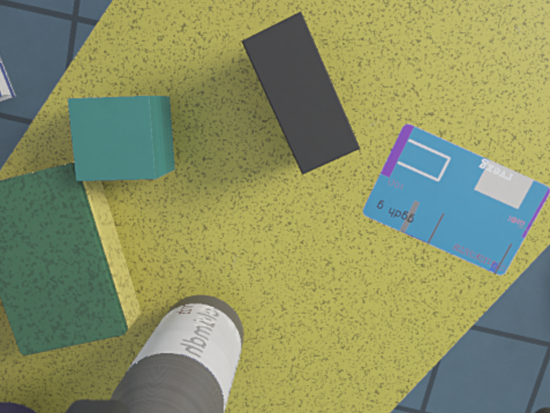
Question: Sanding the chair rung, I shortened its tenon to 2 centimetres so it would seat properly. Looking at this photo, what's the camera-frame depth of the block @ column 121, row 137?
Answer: 26.6 centimetres.

